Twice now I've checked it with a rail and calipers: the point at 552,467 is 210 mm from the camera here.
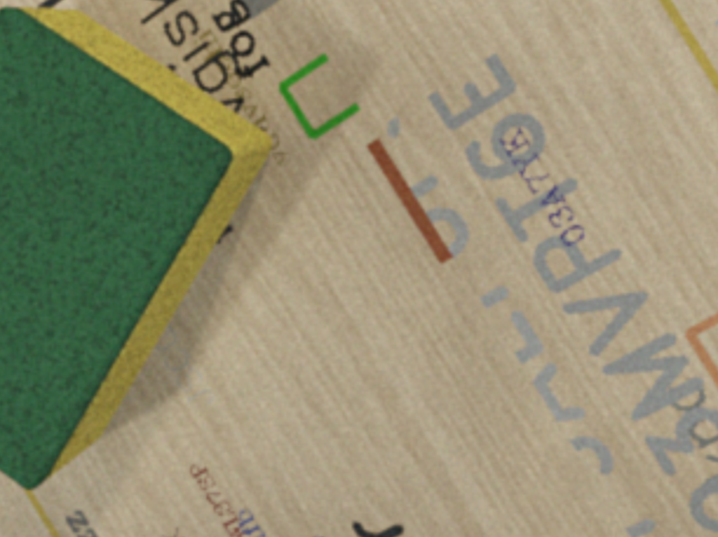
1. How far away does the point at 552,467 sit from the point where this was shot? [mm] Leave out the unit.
210
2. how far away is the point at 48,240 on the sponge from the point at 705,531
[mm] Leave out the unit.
123
